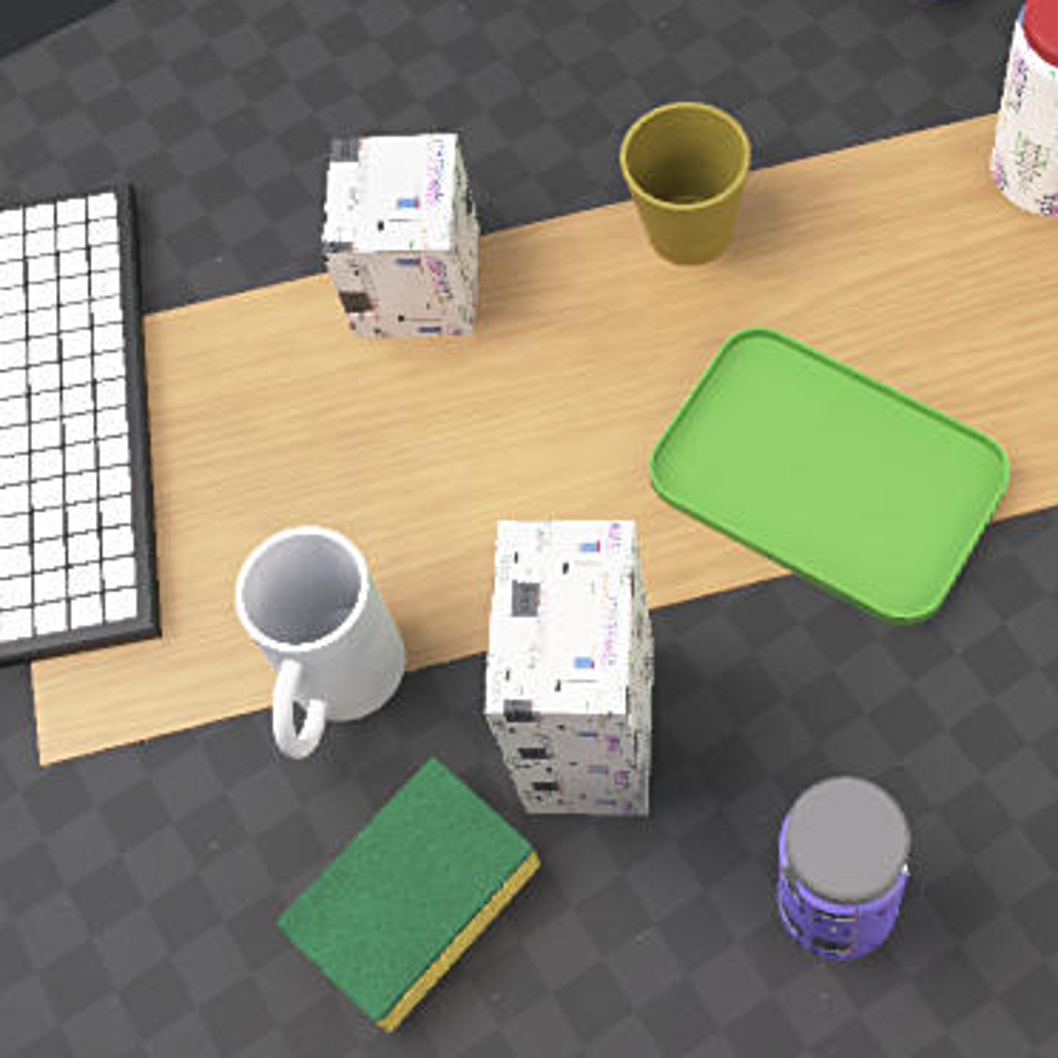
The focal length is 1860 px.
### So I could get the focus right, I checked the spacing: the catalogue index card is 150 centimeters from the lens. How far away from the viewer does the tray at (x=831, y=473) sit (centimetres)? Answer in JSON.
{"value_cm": 104.9}

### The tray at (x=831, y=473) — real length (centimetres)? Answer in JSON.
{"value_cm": 18.4}

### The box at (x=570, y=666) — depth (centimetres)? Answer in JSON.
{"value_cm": 83}

